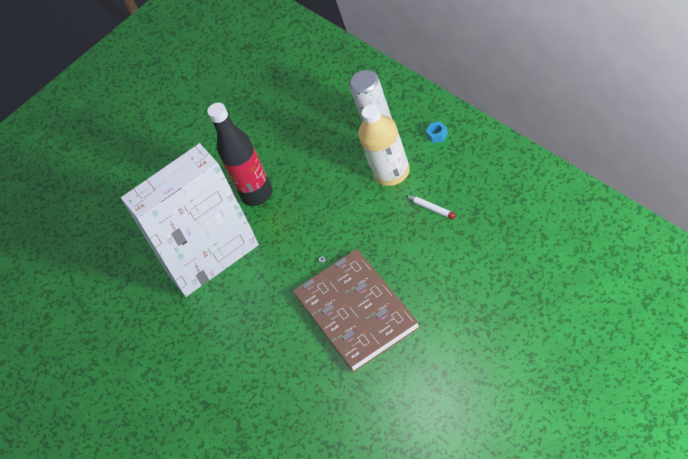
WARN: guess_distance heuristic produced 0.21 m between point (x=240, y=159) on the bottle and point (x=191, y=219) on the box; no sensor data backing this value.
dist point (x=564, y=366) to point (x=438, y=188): 0.43 m.
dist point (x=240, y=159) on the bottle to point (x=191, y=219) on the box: 0.16 m.
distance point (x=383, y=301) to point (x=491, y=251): 0.2 m.
